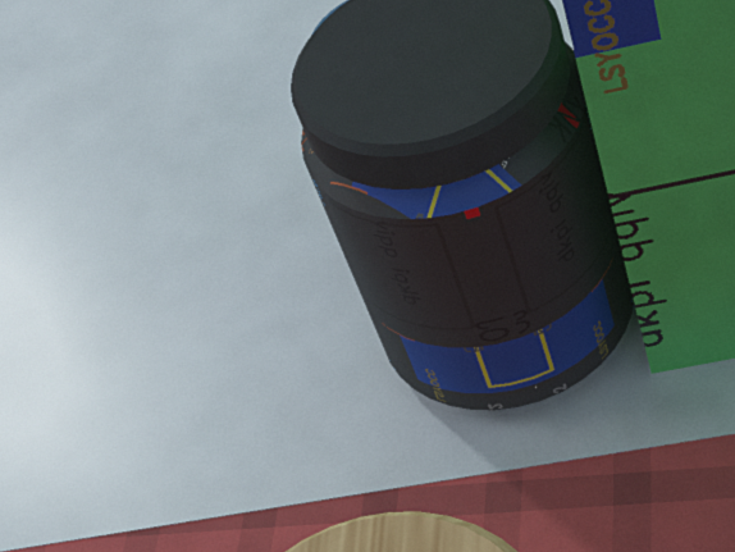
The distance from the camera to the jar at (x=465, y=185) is 38 cm.
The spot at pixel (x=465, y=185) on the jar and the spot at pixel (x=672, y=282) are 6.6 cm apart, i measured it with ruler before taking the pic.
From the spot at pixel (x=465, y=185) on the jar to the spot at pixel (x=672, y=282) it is 6.6 cm.
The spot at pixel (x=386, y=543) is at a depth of 25.8 cm.
